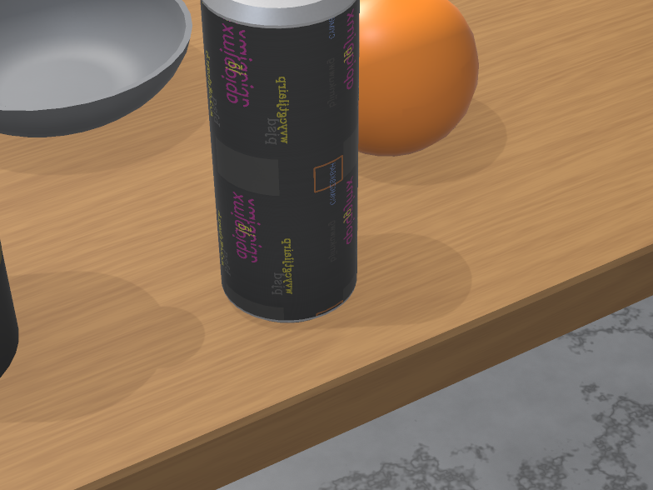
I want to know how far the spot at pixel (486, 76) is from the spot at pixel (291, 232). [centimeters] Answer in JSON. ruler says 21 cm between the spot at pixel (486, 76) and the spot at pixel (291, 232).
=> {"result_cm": 21}
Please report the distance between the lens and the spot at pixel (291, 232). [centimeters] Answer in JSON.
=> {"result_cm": 47}
